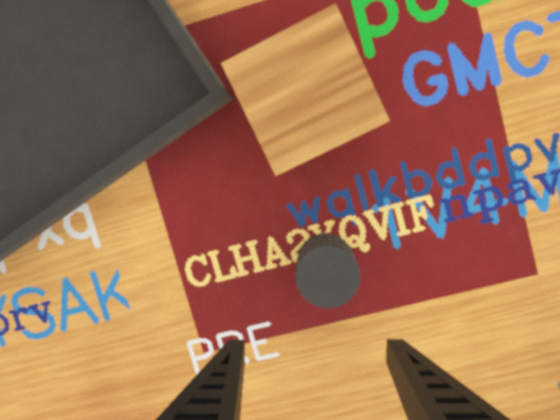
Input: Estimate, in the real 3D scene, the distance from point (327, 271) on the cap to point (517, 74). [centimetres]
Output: About 10cm, straight-line.
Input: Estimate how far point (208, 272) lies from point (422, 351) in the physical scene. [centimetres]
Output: About 9cm.
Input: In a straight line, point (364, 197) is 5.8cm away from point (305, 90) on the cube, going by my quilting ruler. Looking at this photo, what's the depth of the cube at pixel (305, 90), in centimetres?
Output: The camera is 15.6cm from the cube at pixel (305, 90).
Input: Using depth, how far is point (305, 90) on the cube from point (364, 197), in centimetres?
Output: From what you told me, 5.8cm.
